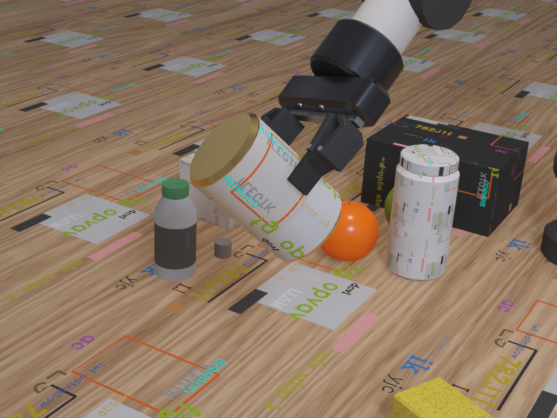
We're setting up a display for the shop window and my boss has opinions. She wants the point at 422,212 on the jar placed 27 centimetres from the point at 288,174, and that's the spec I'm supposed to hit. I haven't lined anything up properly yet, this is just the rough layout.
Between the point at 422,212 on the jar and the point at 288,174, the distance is 34.9 centimetres.
